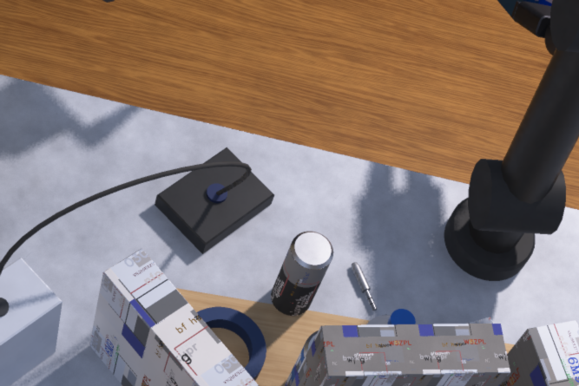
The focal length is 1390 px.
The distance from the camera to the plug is 182 cm.
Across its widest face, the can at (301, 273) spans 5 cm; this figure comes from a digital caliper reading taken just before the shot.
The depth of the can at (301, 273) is 166 cm.
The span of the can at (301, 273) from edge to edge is 5 cm.
